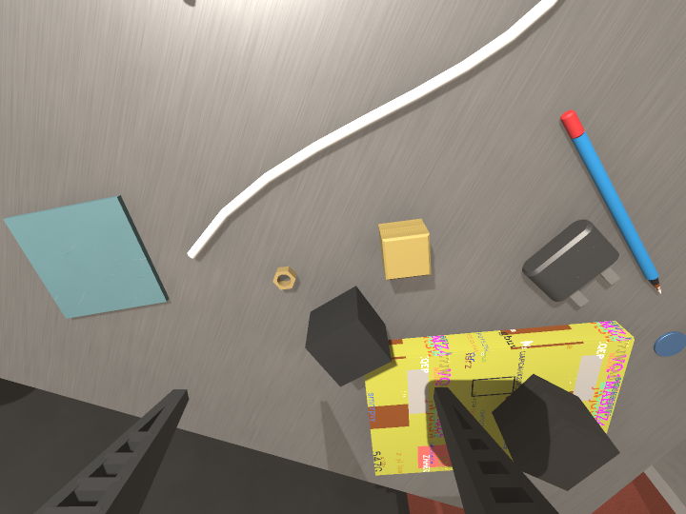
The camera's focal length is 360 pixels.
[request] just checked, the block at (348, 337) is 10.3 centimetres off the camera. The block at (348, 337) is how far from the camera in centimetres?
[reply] 10.3 centimetres.
